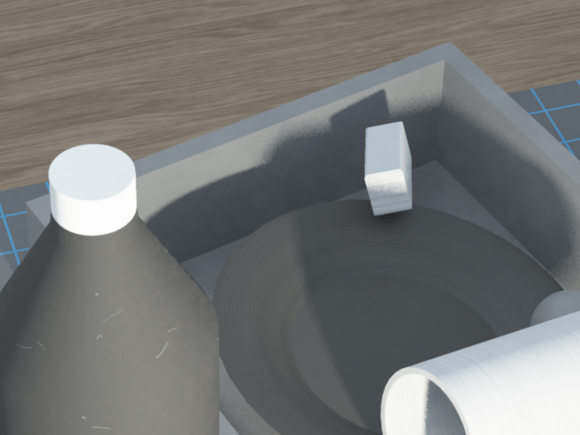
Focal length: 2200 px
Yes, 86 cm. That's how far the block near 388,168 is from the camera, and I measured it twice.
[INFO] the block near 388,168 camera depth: 86 cm
